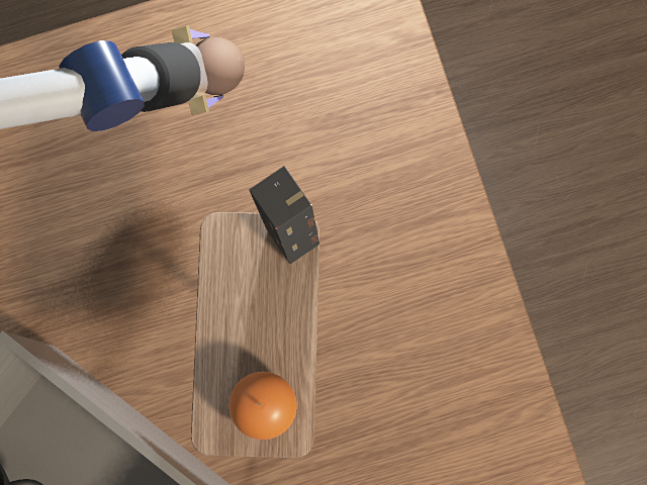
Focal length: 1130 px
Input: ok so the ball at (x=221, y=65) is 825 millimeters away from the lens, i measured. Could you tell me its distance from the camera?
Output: 825 millimeters
